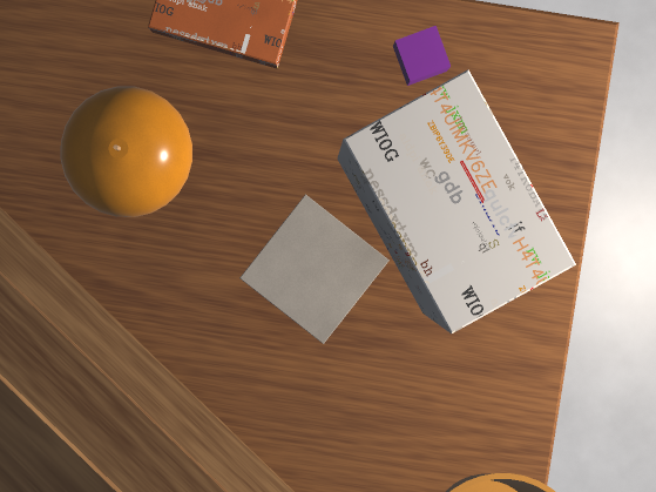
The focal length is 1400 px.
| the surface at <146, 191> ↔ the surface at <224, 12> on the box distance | 11.5 cm |
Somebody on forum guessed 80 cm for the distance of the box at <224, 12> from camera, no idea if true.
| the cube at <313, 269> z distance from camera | 75.7 cm |
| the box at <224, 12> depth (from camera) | 79 cm |
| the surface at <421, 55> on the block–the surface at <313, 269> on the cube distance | 13.8 cm |
